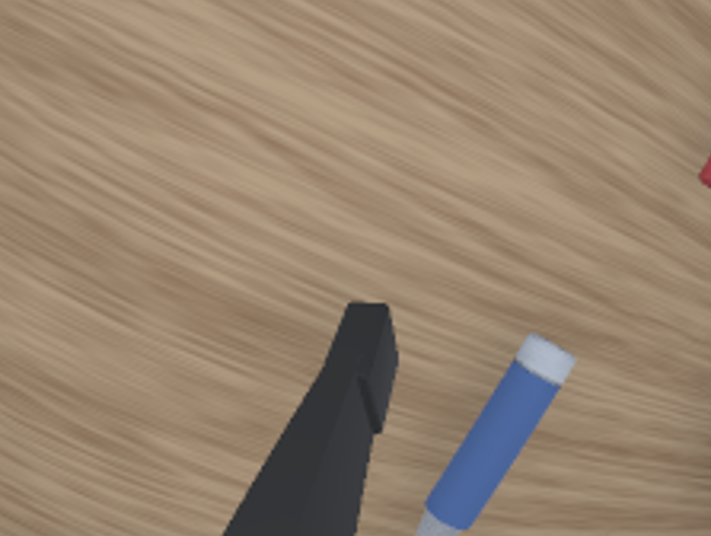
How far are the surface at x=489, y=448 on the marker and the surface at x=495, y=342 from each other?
About 3.1 centimeters apart.

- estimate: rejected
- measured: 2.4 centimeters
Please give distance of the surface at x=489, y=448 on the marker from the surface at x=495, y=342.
I get 2.4 centimeters.

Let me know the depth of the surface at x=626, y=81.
Depth: 11 centimeters.

